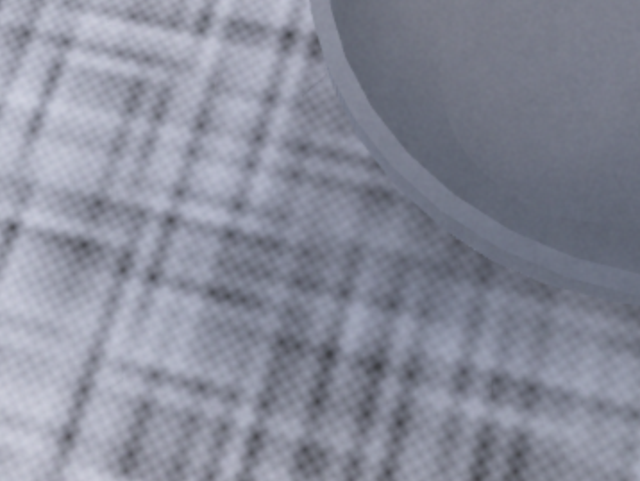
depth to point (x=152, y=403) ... 16 cm
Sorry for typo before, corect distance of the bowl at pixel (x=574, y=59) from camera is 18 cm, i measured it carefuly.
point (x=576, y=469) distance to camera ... 15.8 cm
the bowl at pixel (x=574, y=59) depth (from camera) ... 18 cm
